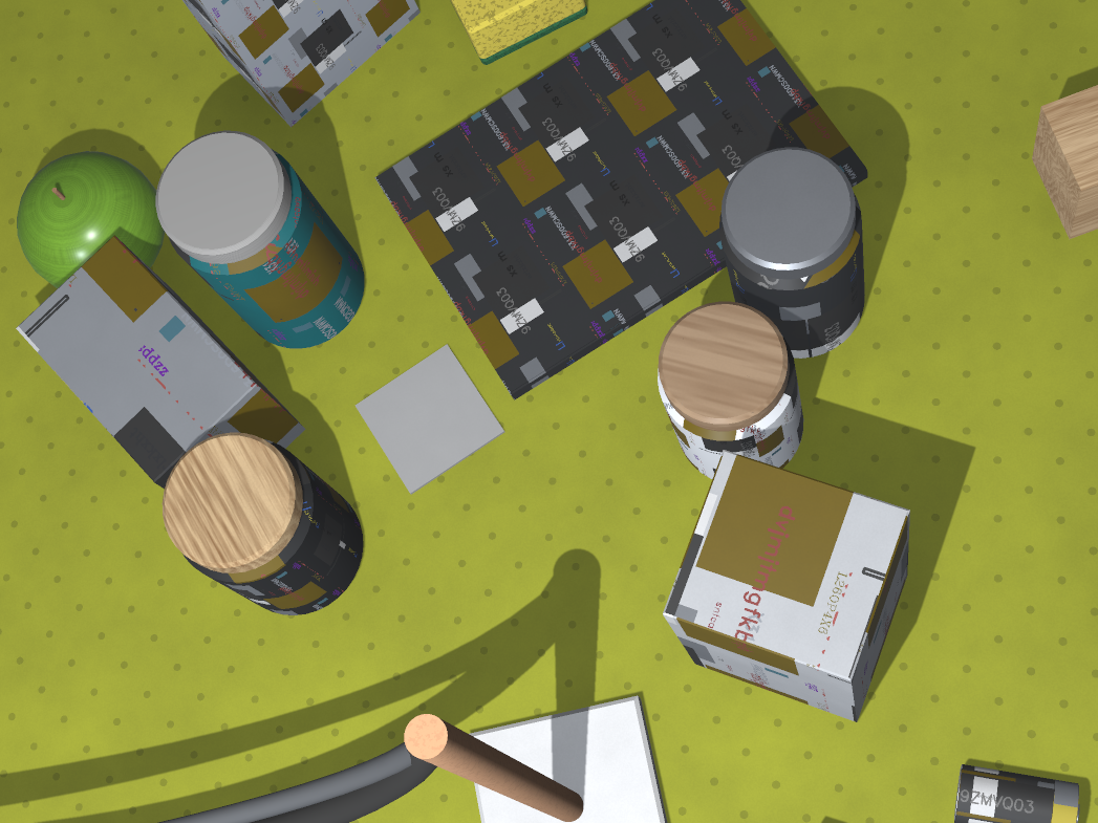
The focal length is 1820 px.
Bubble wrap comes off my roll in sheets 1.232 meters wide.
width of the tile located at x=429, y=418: 0.056 meters.
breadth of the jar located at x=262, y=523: 0.064 meters.
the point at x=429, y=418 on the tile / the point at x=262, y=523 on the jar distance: 0.139 meters.
